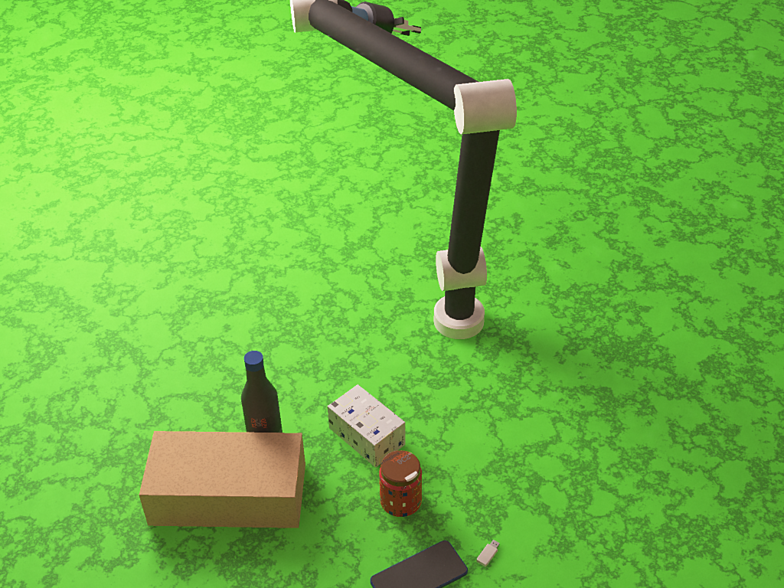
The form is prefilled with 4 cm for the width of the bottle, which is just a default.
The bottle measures 6 cm across.
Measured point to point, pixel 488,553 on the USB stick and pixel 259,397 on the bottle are 44 cm apart.
